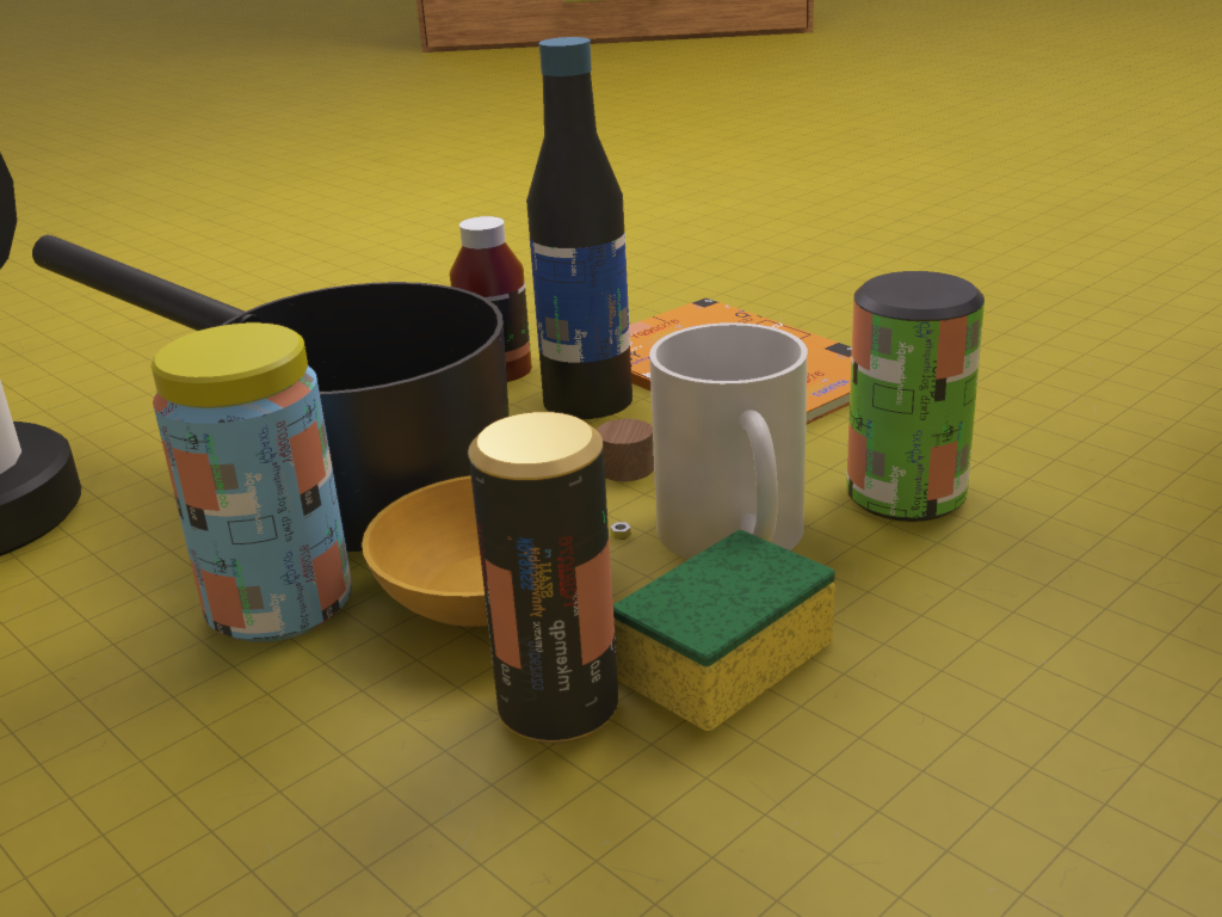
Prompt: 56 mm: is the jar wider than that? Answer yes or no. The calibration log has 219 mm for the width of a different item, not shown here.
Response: Yes

